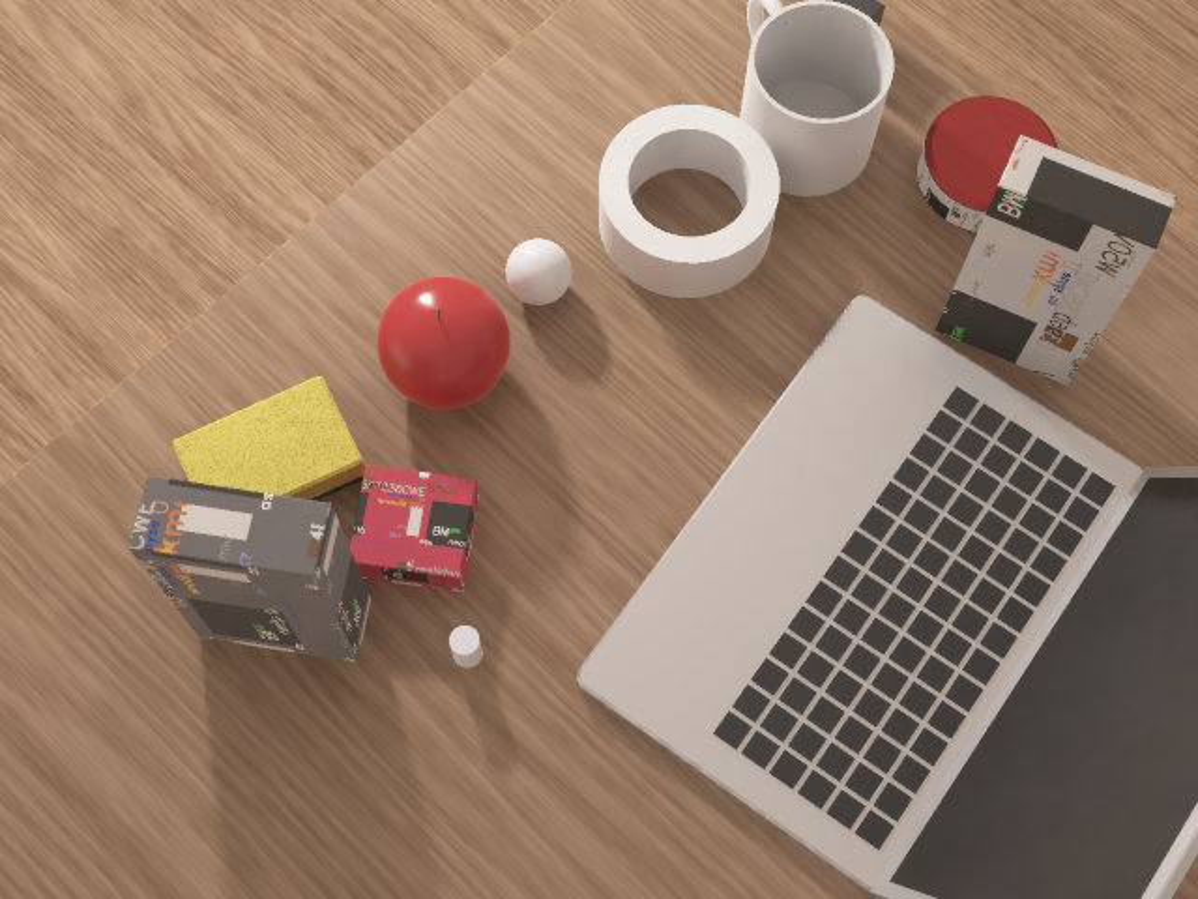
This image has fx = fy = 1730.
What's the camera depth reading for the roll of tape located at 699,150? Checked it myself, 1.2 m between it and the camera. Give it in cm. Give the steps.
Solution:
Distance ≈ 120.0 cm (as stated)
No estimate is needed, so the answer is 120.0 cm.
